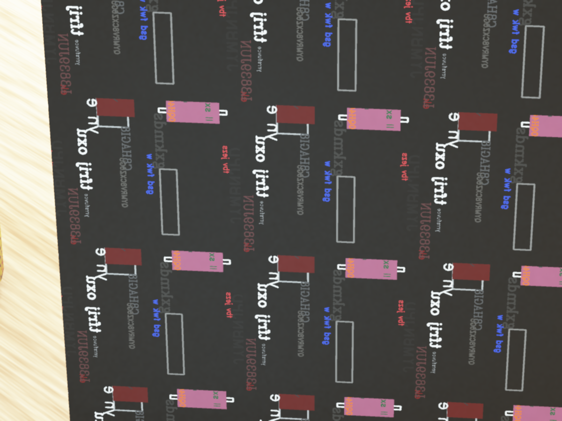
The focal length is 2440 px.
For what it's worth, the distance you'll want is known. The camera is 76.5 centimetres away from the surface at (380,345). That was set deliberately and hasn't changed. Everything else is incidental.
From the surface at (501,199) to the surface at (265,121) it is 7.5 centimetres.
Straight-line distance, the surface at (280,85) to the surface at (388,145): 3.7 centimetres.
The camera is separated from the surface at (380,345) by 76.5 centimetres.
